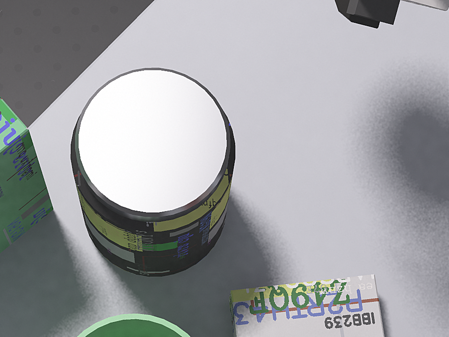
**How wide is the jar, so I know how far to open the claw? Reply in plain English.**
0.084 metres

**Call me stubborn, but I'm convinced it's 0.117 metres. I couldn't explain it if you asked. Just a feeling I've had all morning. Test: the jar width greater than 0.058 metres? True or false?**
true

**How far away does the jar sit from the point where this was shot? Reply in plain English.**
Roughly 0.758 metres from the viewpoint.

